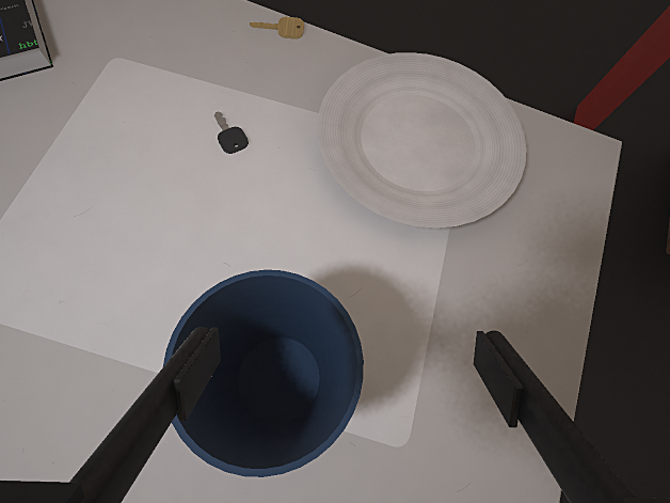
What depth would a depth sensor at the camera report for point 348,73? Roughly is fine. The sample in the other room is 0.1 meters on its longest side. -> 0.37 meters.
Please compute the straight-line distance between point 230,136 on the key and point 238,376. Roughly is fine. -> 0.21 meters.
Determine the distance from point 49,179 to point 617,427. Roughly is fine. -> 1.42 meters.
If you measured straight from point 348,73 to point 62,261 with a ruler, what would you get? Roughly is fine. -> 0.29 meters.
